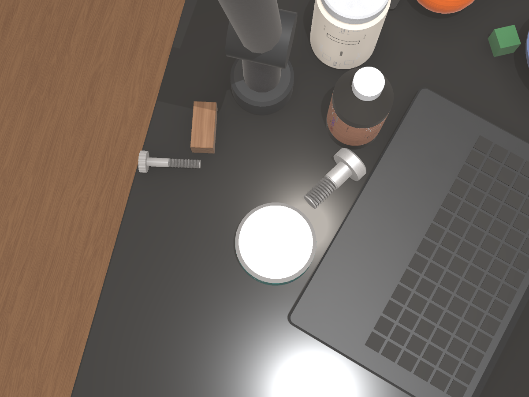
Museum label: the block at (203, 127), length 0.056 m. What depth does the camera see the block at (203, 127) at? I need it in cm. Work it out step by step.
True size = 5.6 cm (from the question)
Edge pixels: (202, 152), (205, 102)
Apparent size = sqrt((205 - 202)**2 + (152 - 102)**2) = 50 px
Focal length ~ 700 px
Distance from the camera = focal length * true size / apparent size = 700 * 5.6 / 50 = 78.4 cm
